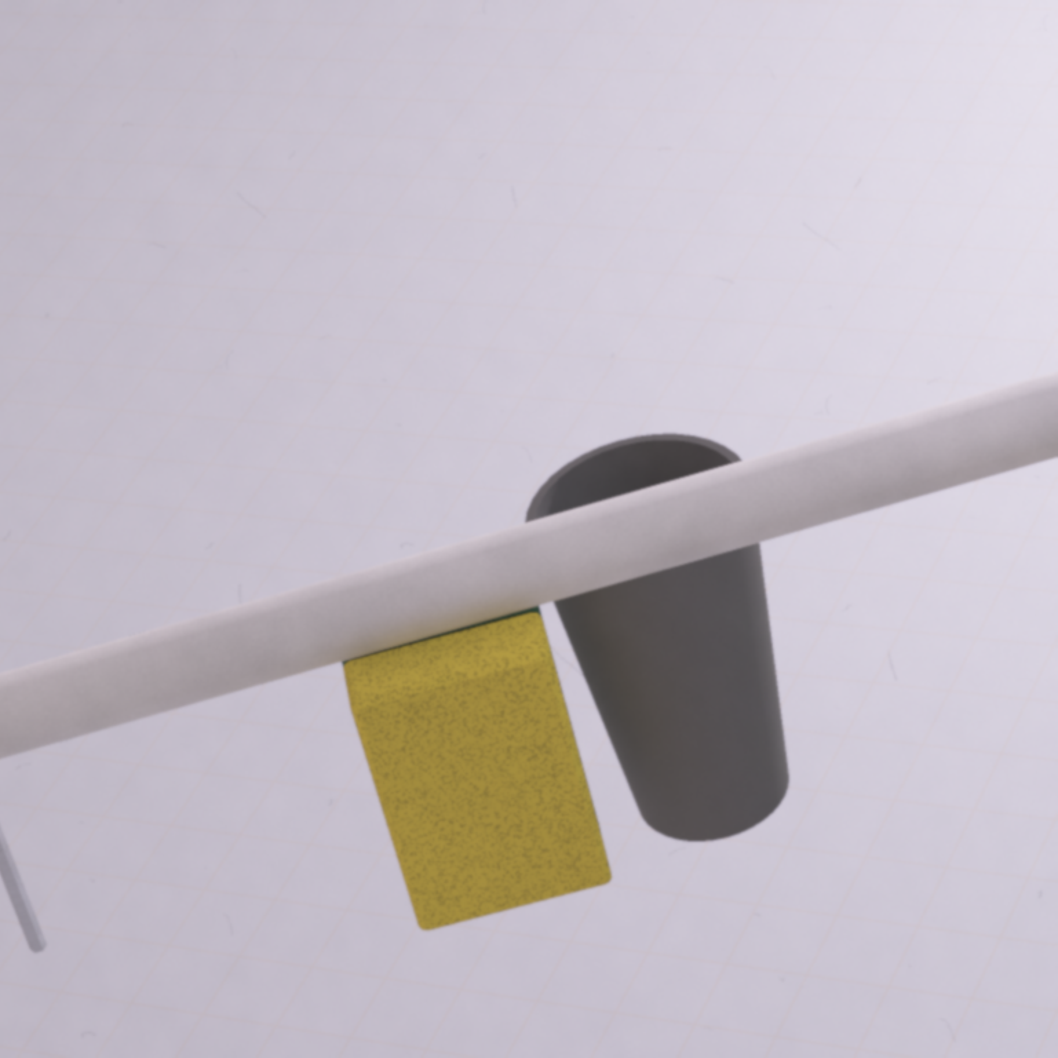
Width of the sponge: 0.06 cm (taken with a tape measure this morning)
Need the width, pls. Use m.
0.06 cm can't be right. It looks like about 0.06 m.
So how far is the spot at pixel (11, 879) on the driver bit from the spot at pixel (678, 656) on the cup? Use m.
0.2 m
